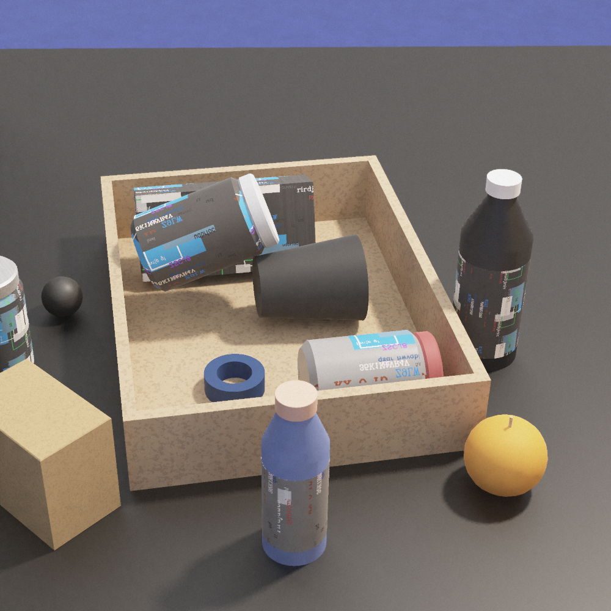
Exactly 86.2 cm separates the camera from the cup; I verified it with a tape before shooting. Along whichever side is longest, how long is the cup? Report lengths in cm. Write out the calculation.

Distance: about 86.2 cm, as given
Endpoints: (253, 285), (367, 276)
Size in pixels = sqrt((367 - 253)^2 + (285 - 276)^2) = 114 px
Focal length: about 1140 px
Actual size = distance * size in pixels / focal length = 86.2 * 114 / 1140 = 8.6 cm
